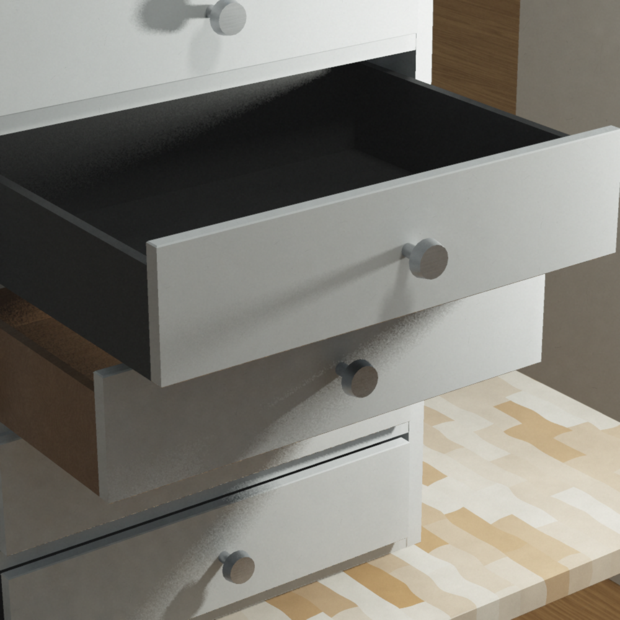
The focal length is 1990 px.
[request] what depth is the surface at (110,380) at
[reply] ~1.3m
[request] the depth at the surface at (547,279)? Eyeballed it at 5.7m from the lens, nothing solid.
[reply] ~3.2m
